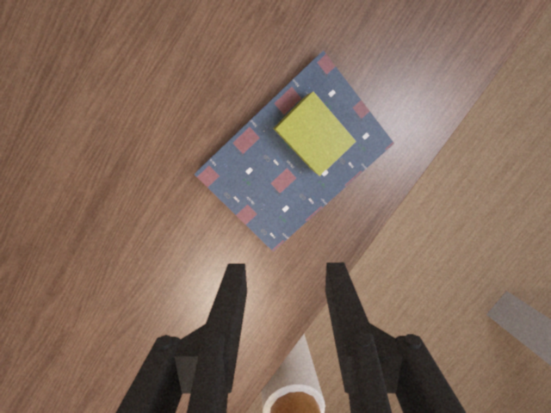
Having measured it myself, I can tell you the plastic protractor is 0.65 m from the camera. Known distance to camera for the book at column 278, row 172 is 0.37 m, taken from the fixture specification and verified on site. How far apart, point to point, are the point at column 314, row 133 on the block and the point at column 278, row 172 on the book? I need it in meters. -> 0.064 m
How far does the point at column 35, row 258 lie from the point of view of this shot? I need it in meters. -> 0.383 m
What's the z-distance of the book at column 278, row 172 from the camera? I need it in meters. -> 0.37 m
